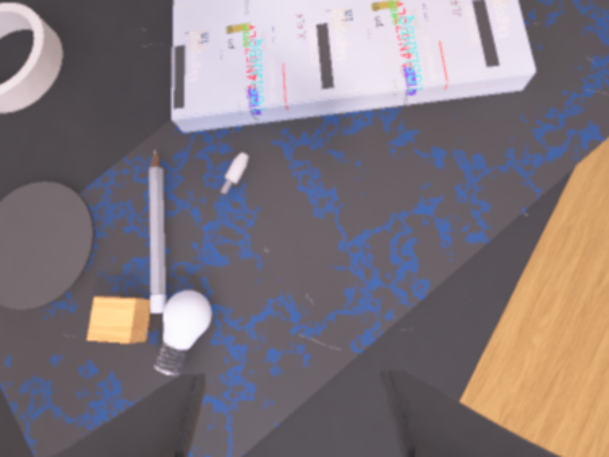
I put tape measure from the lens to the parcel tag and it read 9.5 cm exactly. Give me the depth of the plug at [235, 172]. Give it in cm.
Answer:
29.9
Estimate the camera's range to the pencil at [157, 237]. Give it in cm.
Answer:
29.5
